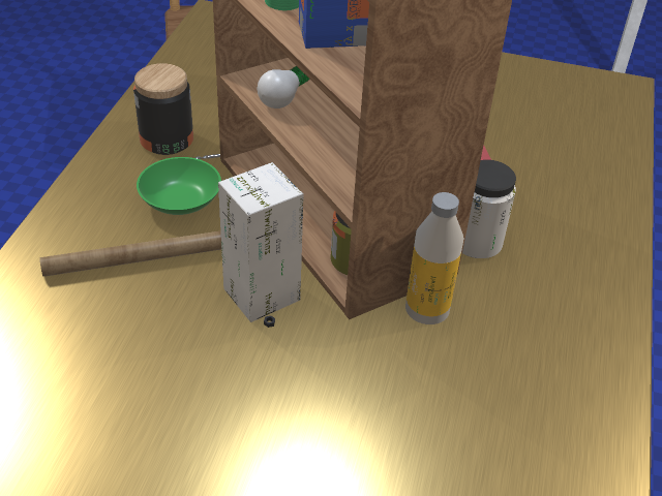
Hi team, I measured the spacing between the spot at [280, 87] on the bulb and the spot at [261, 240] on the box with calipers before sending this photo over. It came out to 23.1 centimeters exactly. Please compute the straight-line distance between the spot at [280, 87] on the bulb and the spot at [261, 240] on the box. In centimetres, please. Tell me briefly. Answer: Straight line: 23.1 centimeters.
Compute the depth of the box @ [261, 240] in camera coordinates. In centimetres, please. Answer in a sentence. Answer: The depth is 104 centimeters.
